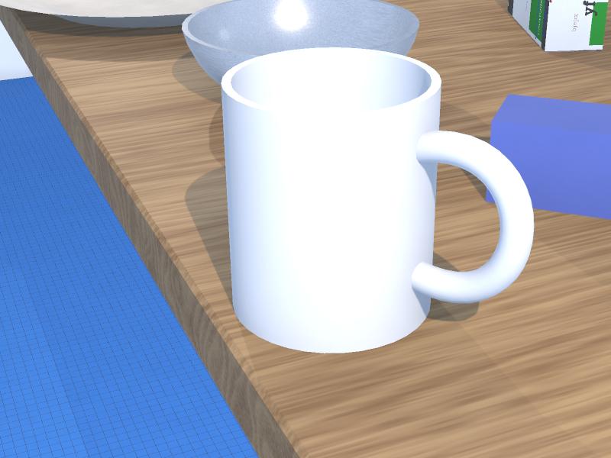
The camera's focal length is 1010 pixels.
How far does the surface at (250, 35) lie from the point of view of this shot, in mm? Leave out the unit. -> 575
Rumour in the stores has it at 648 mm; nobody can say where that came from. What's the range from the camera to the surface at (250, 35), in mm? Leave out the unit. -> 575
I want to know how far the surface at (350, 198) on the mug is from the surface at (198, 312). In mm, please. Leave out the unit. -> 89
